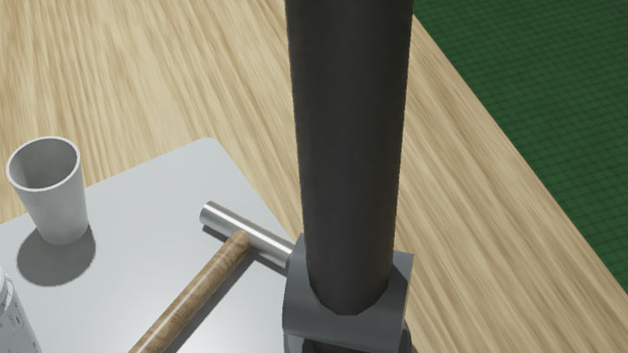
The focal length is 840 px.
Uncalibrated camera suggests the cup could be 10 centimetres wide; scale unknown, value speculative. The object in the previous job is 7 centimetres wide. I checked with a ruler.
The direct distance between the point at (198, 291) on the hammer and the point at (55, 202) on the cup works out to 17 centimetres.
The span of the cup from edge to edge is 7 centimetres.
